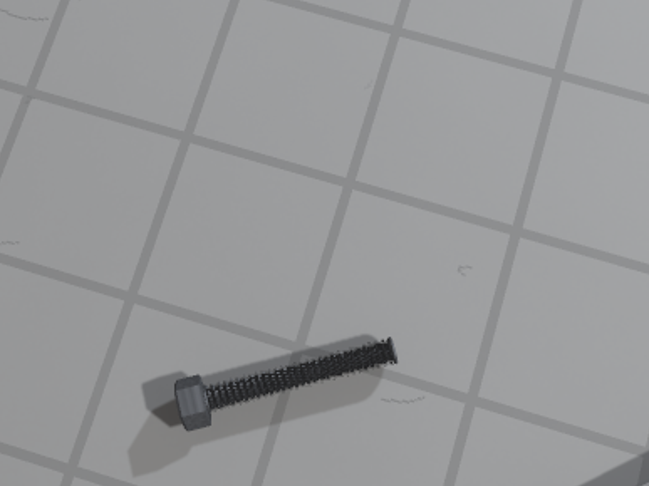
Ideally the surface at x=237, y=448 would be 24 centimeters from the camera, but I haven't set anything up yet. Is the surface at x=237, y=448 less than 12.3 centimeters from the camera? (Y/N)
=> N
